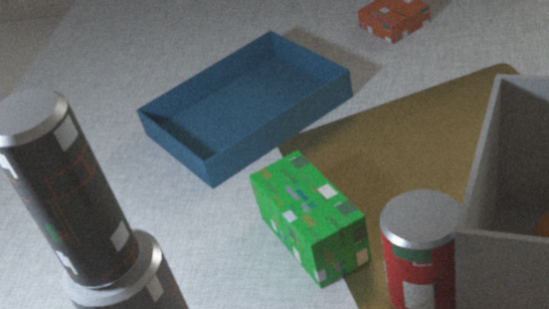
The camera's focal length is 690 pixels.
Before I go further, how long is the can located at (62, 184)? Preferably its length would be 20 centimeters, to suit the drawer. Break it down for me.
Depth: about 43.9 cm
Edge pixels: (12, 94), (107, 284)
Span in pixels = sqrt((107 - 12)^2 + (284 - 94)^2) = 212 px
True span = depth * span in pixels / focal length = 43.9 * 212 / 690 = 13.5 cm
